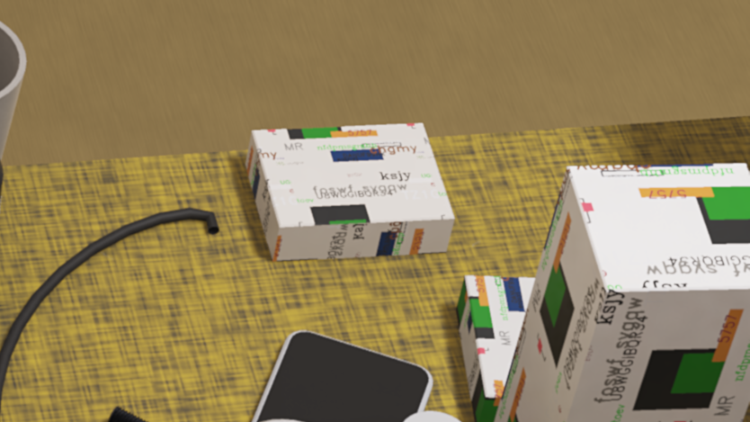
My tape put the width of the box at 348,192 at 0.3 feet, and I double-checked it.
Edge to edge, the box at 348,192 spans 0.3 feet.
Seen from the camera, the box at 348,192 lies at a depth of 5.3 feet.
